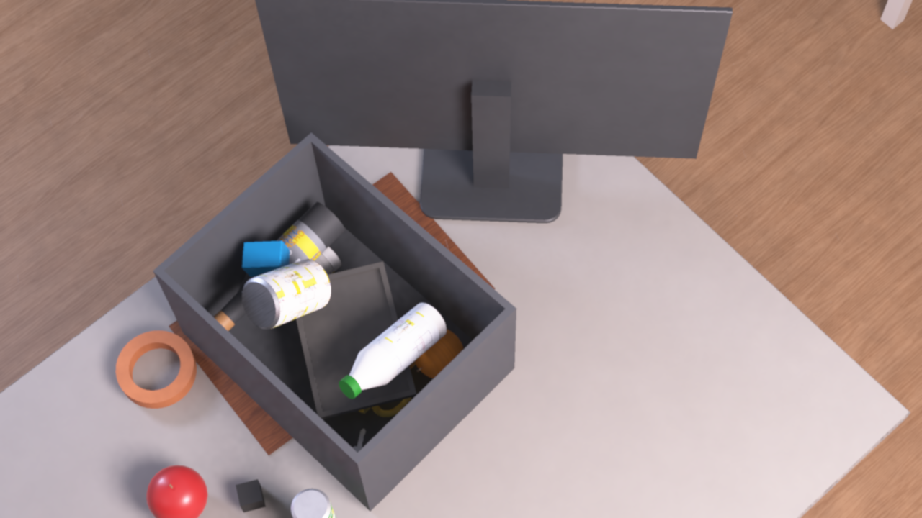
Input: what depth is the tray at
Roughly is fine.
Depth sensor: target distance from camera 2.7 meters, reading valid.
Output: 2.7 meters
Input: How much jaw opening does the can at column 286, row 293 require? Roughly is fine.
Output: roughly 0.1 meters
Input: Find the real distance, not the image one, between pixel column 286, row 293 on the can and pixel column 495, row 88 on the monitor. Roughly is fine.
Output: roughly 0.5 meters
